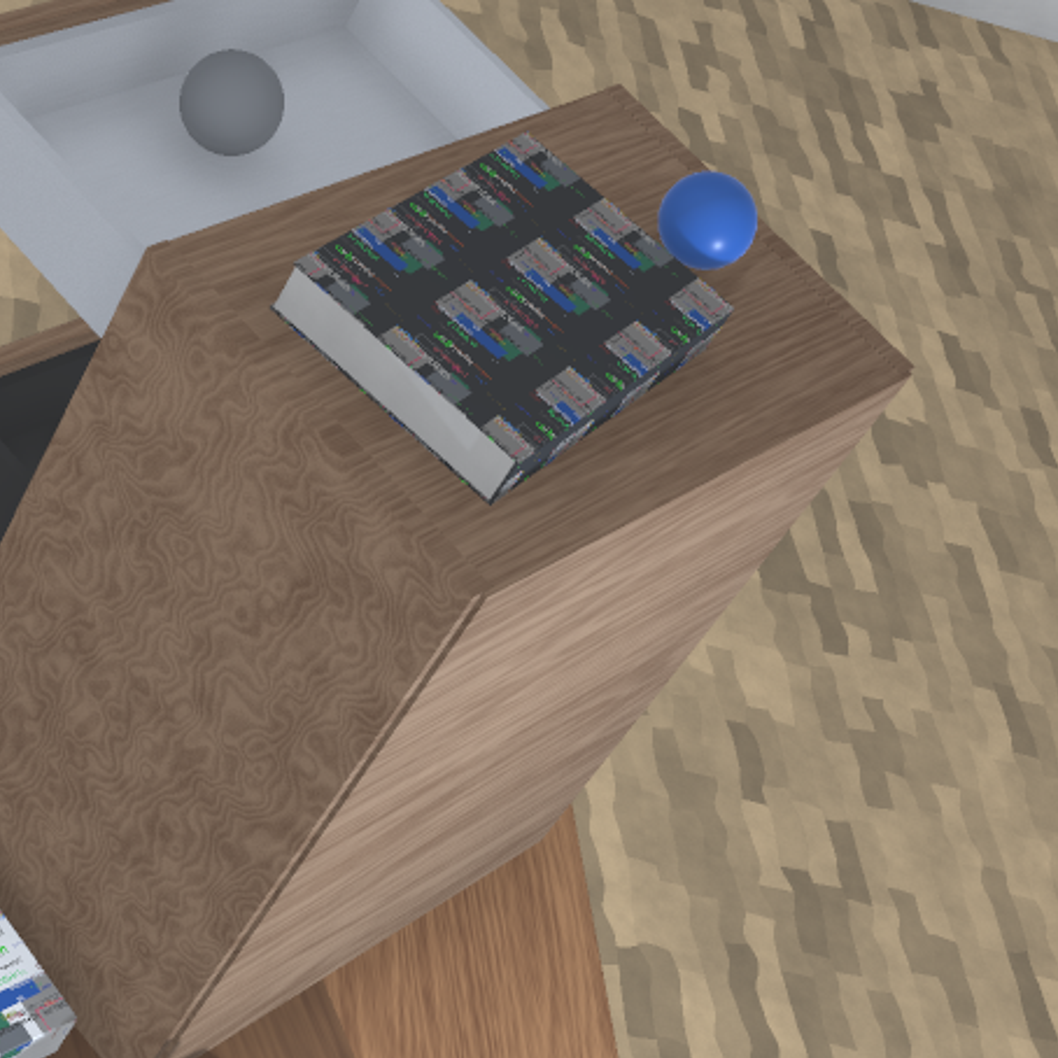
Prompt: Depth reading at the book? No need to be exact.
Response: 5 ft

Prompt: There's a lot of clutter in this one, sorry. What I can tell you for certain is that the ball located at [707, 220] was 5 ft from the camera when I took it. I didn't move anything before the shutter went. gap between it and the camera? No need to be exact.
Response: 5 ft

